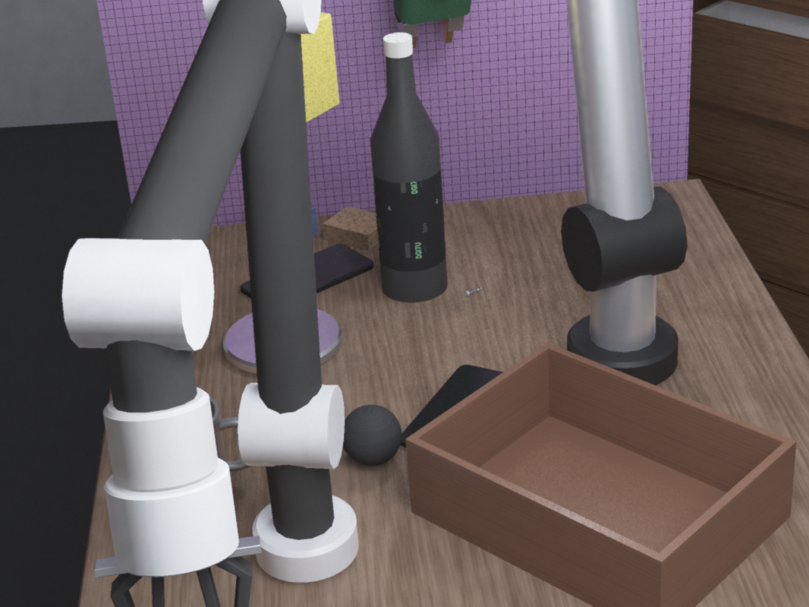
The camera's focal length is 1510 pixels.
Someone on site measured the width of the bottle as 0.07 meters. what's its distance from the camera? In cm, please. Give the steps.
Actual size = 7.0 cm (from the question)
Edge pixels: (373, 170), (440, 165)
Apparent size = sqrt((440 - 373)^2 + (170 - 165)^2) = 67 px
Distance from the camera = focal length * actual size / apparent size = 1510 * 7.0 / 67 = 157.8 cm
